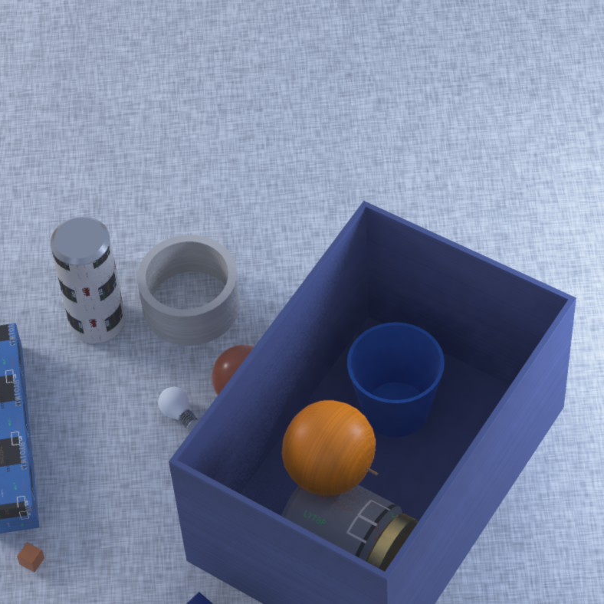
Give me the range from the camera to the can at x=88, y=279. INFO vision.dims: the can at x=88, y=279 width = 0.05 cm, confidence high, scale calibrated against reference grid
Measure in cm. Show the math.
0.05 cm can't be right, so I'll go by the picture.
Physical size ≈ 5.1 cm
Edges: (60, 286), (116, 273)
Apparent size = √((116 - 60)² + (286 - 273)²) = 57 px
Focal length ≈ 2130 px
Distance from the camera = focal length × physical size / apparent size = 2130 × 5.1 / 57 = 190.6 cm
